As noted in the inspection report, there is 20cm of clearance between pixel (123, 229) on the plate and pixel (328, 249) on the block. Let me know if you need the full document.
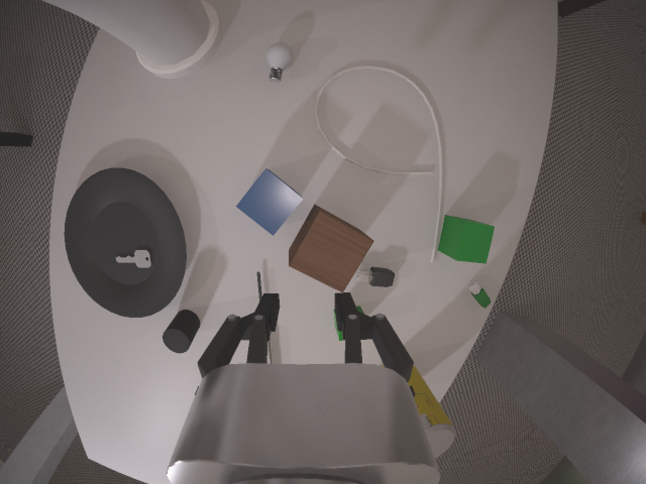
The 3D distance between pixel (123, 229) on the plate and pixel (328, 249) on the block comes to 20cm.
